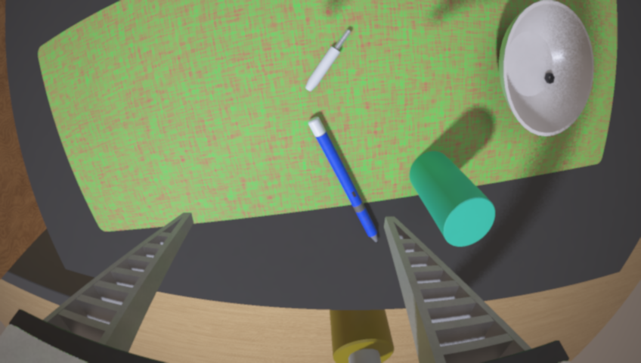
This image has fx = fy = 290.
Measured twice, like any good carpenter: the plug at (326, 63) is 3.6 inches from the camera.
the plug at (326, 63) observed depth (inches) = 3.6
